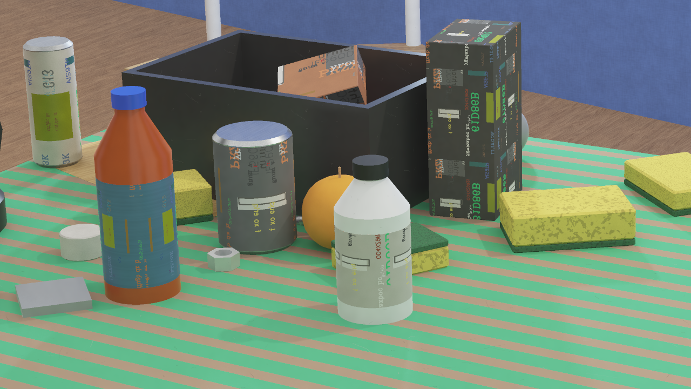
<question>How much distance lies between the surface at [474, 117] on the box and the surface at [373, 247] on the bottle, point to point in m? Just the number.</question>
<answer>0.28</answer>
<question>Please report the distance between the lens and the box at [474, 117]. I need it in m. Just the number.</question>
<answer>1.8</answer>
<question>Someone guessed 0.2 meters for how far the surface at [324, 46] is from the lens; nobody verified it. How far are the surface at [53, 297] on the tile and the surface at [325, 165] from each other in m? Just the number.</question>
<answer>0.31</answer>
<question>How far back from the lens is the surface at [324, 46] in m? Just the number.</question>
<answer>2.02</answer>
